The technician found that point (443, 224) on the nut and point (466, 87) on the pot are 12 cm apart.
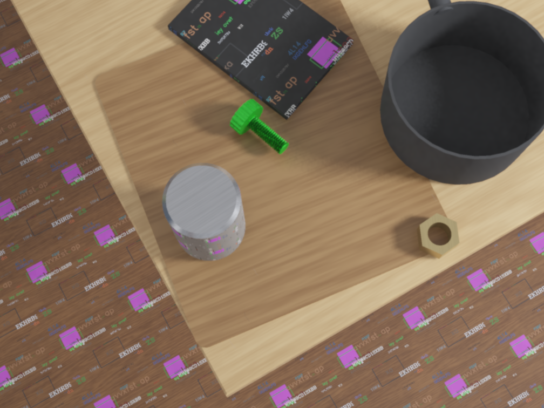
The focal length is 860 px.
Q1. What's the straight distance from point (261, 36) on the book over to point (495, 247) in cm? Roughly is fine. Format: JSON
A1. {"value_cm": 71}

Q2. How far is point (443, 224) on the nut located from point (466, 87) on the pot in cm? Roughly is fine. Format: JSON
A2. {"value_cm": 12}

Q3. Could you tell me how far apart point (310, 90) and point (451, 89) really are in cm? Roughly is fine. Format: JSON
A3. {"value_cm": 11}

